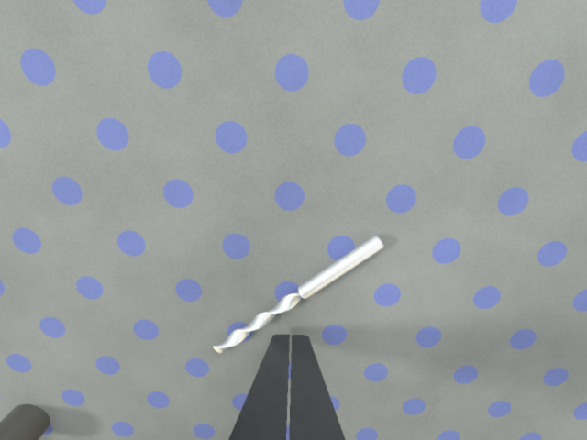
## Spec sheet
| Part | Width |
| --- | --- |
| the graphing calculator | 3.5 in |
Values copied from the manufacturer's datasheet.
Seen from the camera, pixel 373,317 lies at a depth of 4.1 in.
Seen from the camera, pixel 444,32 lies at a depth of 3 in.
